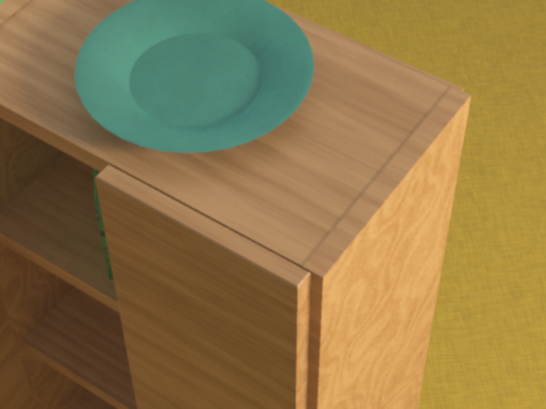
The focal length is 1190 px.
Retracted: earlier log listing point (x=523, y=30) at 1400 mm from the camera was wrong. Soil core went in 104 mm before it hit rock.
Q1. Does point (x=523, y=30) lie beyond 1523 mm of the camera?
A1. yes

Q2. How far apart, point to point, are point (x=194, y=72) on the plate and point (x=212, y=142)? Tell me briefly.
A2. The distance from point (x=194, y=72) on the plate to point (x=212, y=142) is 78 mm.

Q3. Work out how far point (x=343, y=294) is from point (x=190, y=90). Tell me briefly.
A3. Point (x=343, y=294) and point (x=190, y=90) are 175 mm apart.

